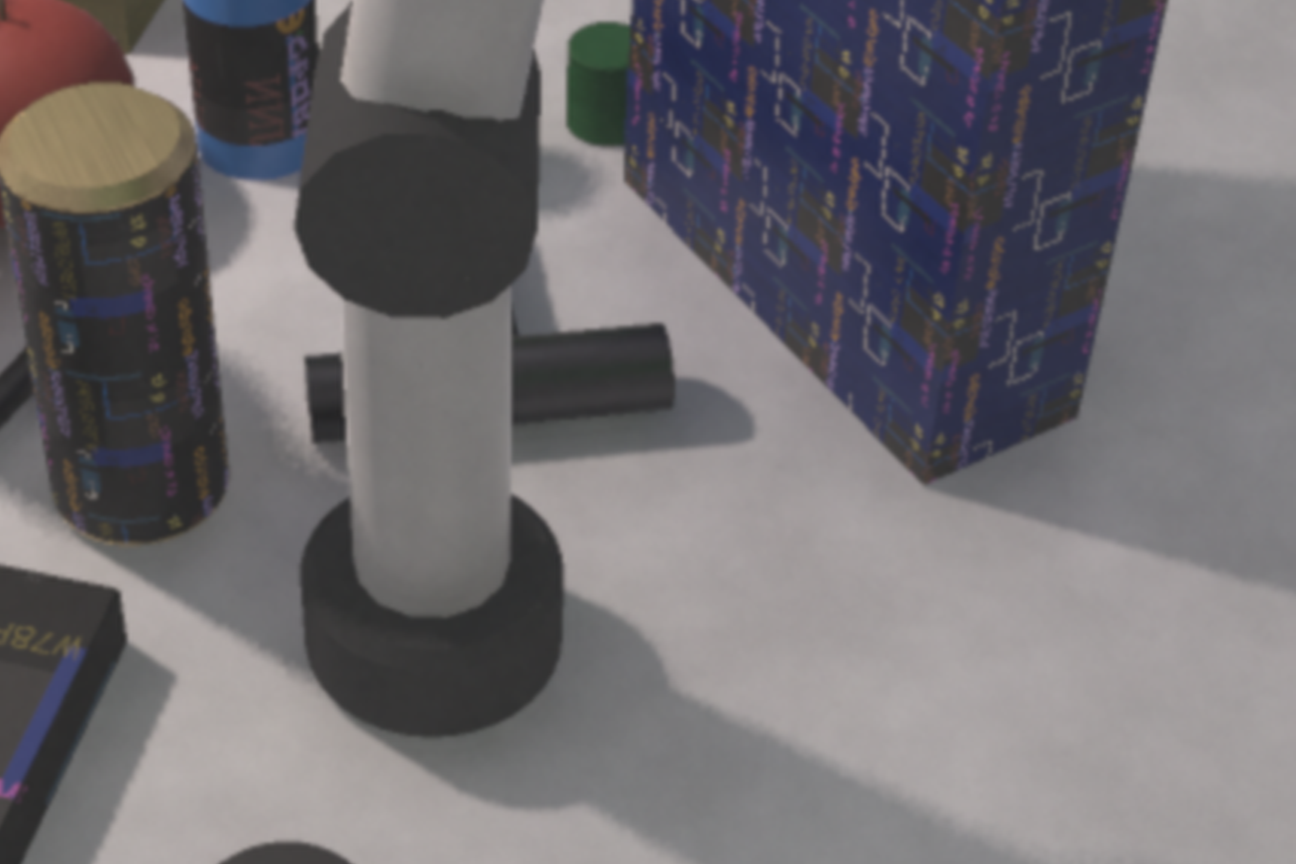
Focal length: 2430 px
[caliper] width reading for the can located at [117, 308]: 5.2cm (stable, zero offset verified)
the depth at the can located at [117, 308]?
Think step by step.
Physical size ≈ 5.2 cm, as given
Opposite edges: (22, 323), (212, 304)
Size in the image = √((212 − 22)² + (323 − 304)²) = 191 px
Depth = focal length × physical size / size in the image = 2430 × 5.2 / 191 = 66.2 cm
